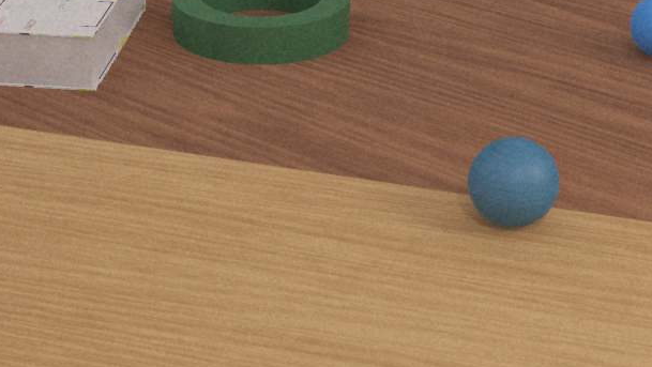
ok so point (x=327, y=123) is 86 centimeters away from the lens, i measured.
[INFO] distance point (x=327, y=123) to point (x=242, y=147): 5.9 centimeters
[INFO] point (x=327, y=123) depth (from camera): 86 centimeters
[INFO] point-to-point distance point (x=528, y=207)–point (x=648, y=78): 24.2 centimeters
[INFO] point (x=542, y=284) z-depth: 70.1 centimeters
